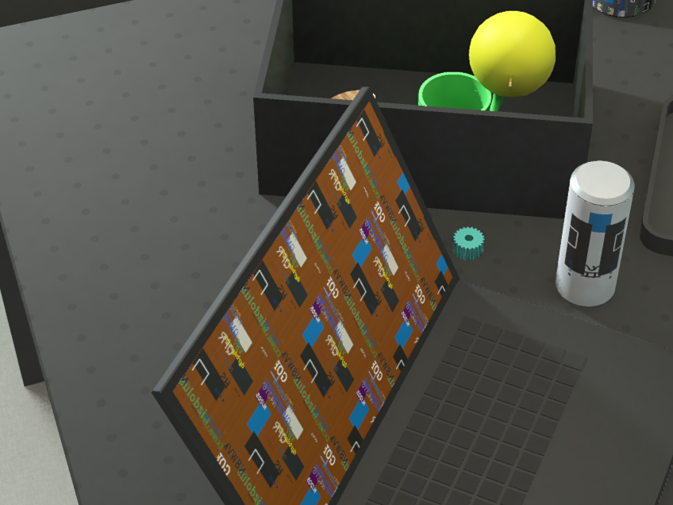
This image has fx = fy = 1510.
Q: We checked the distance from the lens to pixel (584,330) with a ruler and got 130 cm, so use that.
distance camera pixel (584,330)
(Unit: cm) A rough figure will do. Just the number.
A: 130
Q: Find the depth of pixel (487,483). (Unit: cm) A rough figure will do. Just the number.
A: 119
